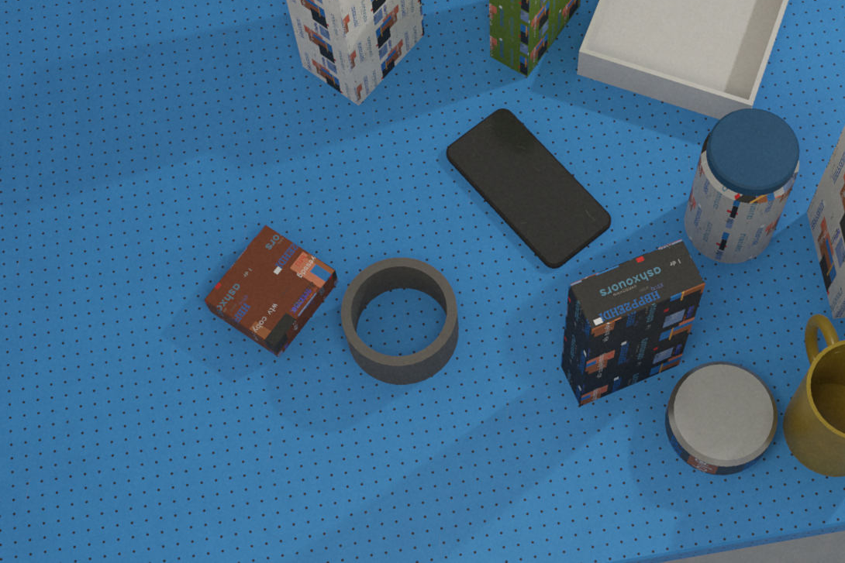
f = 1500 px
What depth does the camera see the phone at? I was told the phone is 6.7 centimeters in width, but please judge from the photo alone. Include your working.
Physical size: about 7.1 cm
Endpoints: (498, 215), (557, 160)
Size in the image = sqrt((557 - 498)^2 + (215 - 160)^2) = 81 px
Depth = focal length * physical size / size in the image = 1500 * 7.1 / 81 = 131.5 cm
